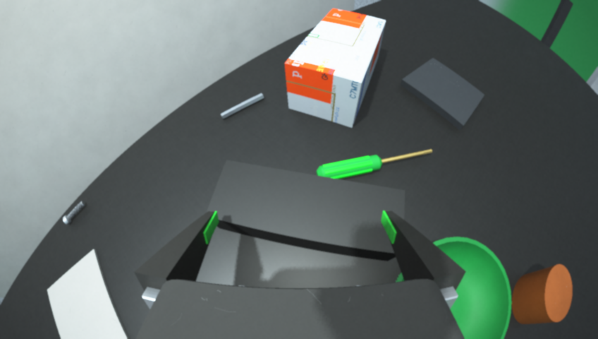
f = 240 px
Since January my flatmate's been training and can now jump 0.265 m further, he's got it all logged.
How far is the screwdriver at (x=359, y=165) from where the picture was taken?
0.176 m
